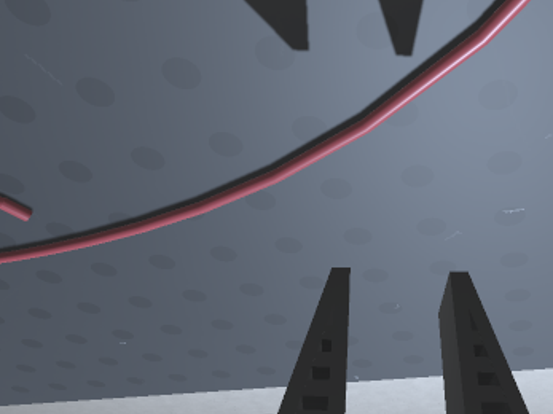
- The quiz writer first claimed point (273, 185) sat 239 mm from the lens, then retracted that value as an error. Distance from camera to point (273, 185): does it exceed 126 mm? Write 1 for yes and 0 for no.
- 1
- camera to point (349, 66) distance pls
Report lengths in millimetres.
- roughly 142 mm
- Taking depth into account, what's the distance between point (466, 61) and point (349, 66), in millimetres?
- roughly 30 mm
